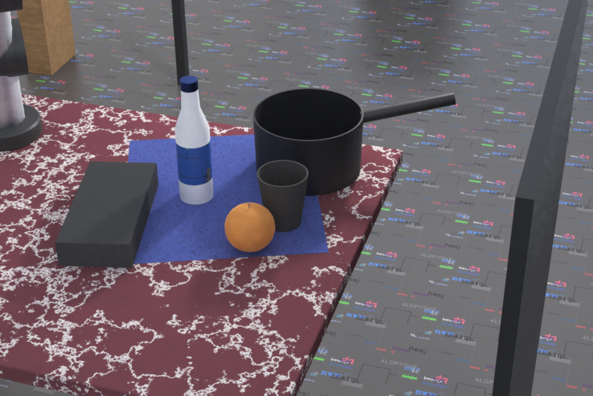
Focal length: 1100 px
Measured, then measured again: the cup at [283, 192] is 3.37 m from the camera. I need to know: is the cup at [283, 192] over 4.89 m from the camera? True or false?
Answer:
false
